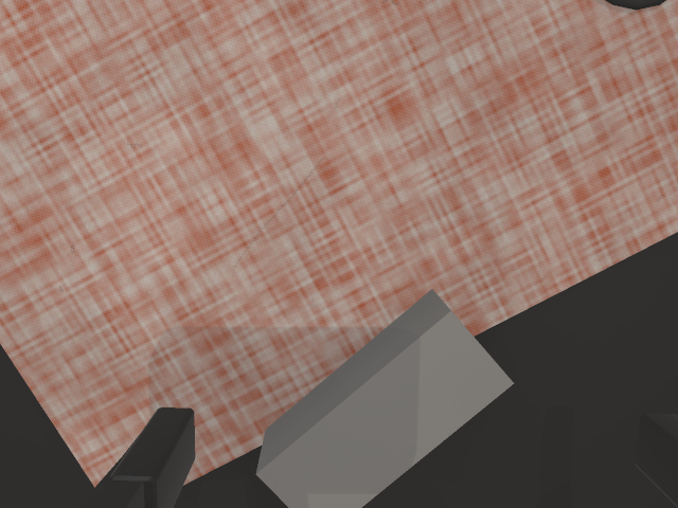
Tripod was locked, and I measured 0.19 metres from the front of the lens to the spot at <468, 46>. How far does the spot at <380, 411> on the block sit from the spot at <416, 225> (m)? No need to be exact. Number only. 0.06
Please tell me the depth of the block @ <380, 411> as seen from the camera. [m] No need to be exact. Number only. 0.18
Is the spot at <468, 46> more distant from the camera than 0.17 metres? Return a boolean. True
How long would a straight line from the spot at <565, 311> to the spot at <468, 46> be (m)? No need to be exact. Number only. 0.1
